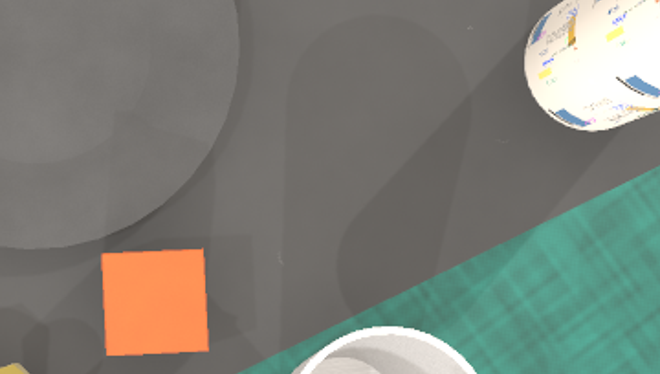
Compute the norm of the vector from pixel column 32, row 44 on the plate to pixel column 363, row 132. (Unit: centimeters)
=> 16.7 cm
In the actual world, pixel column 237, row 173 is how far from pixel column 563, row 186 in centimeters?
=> 16.1 cm
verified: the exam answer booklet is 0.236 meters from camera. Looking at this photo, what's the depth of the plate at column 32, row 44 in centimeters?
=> 44 cm
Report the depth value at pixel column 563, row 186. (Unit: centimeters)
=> 49.2 cm
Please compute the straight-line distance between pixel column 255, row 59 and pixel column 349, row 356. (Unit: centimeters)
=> 15.1 cm
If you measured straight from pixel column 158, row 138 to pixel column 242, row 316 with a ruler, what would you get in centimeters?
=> 9.4 cm
